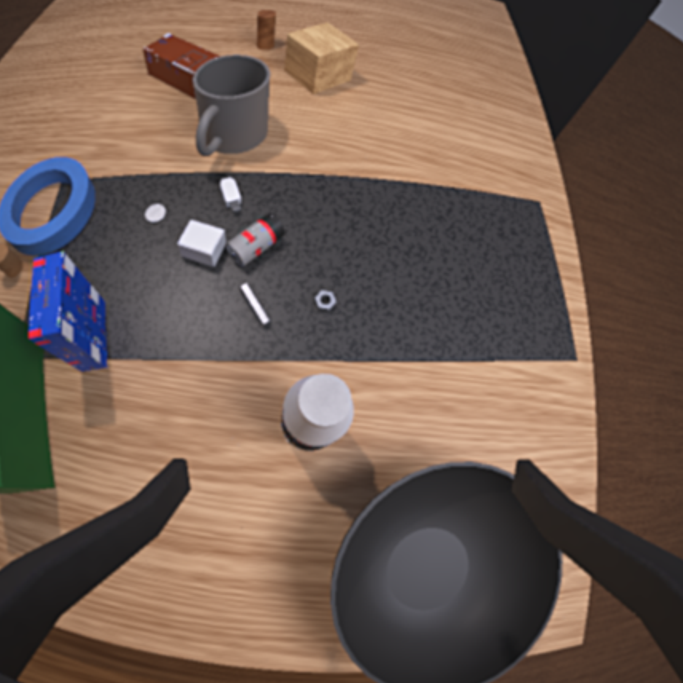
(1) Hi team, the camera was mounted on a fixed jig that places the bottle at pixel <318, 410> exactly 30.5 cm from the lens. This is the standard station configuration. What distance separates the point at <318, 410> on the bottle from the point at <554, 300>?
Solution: 41.3 cm.
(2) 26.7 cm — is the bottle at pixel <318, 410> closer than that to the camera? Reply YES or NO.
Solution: NO.
